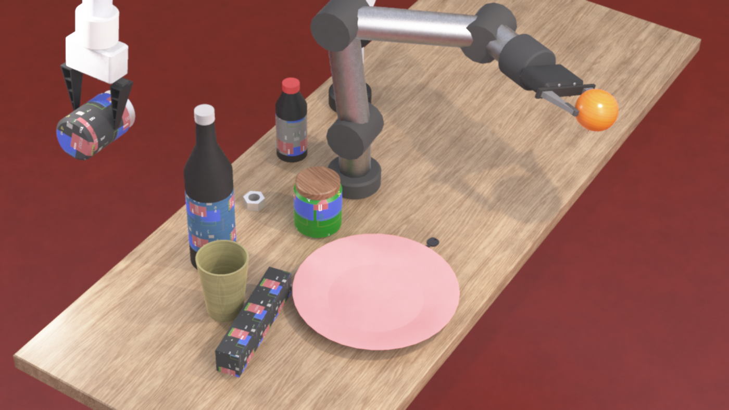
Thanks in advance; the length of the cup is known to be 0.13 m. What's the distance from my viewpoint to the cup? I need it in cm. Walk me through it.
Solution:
Real span = 13.0 cm (as stated)
Endpoints: (215, 320), (224, 240)
Span in the image = √((224 − 215)² + (320 − 240)²) = 81 px
Focal length ≈ 1440 px
Distance = focal length × real span / span in the image = 1440 × 13.0 / 81 = 231.1 cm
